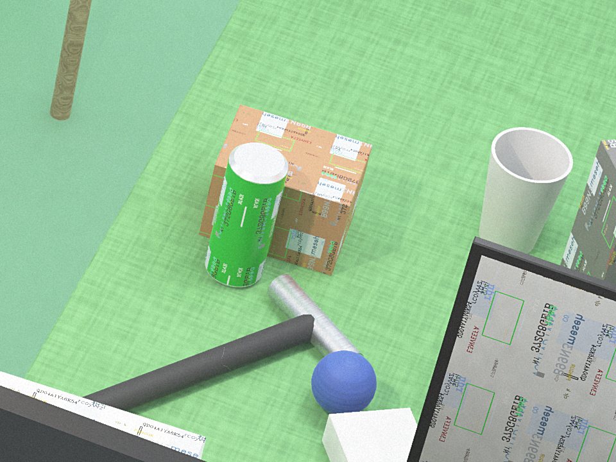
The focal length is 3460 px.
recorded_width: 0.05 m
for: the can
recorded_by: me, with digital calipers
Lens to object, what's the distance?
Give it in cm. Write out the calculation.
True size ≈ 5.0 cm (from the question)
Opposite edges: (217, 208), (275, 222)
Size in pixels = sqrt((275 - 217)^2 + (222 - 208)^2) = 60 px
Distance from the camera = focal length * true size / size in pixels = 3460 * 5.0 / 60 = 288.3 cm
